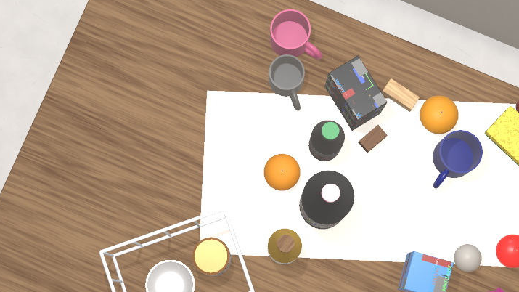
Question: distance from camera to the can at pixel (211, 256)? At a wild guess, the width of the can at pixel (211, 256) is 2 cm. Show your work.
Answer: Real size ~ 6.7 cm
Endpoints: (192, 256), (230, 256)
Apparent size = 230 - 192 = 38 px
Focal length ~ 1420 px
Distance from the camera = focal length * real size / apparent size = 1420 * 6.7 / 38 = 250.4 cm
